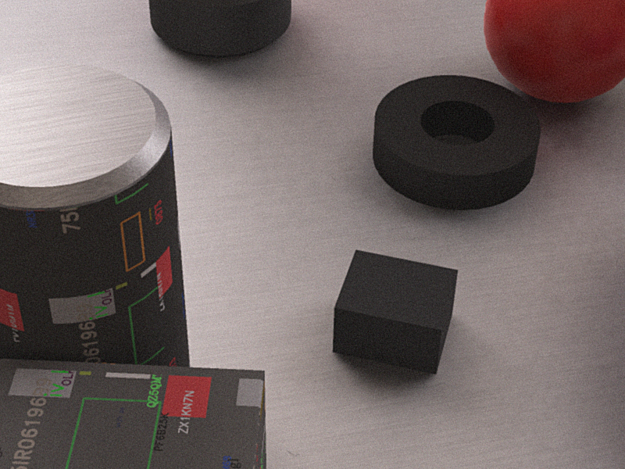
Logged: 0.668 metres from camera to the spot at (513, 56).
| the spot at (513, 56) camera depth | 0.668 metres |
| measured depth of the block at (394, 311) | 0.536 metres |
